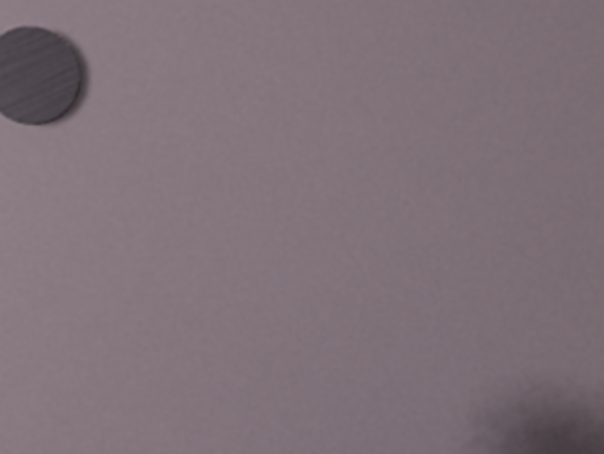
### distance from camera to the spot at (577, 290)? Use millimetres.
Approx. 189 millimetres

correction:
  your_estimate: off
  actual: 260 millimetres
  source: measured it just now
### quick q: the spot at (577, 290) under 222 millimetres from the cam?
No

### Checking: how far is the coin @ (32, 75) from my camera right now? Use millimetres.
Approx. 224 millimetres

